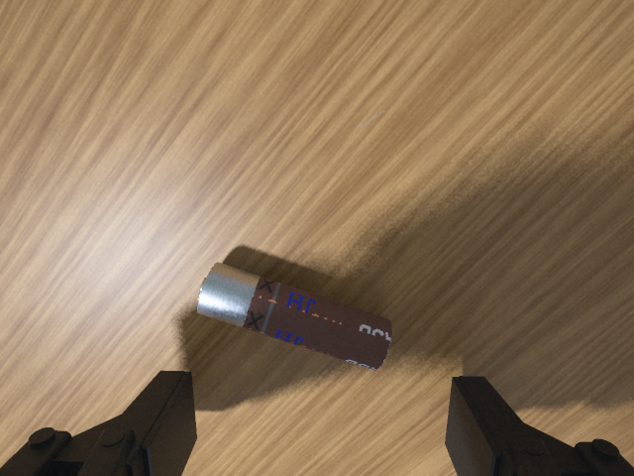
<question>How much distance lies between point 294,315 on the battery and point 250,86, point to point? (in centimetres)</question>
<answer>~5.8 centimetres</answer>
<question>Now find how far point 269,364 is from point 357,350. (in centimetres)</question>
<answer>~3.2 centimetres</answer>
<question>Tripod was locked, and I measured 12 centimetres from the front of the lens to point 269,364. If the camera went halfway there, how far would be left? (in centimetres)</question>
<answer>6 centimetres</answer>
